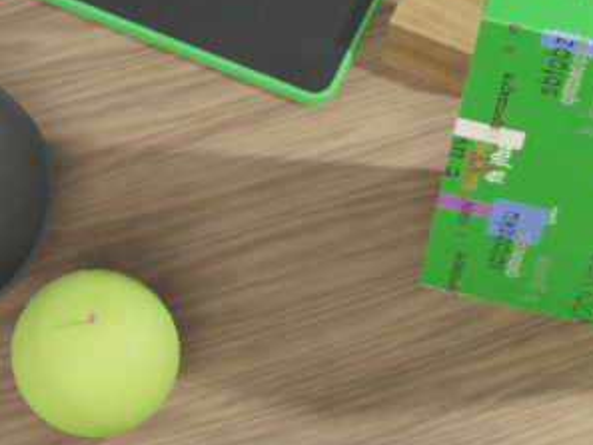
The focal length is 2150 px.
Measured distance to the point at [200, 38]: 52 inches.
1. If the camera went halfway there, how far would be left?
26 inches
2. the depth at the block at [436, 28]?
50.8 inches
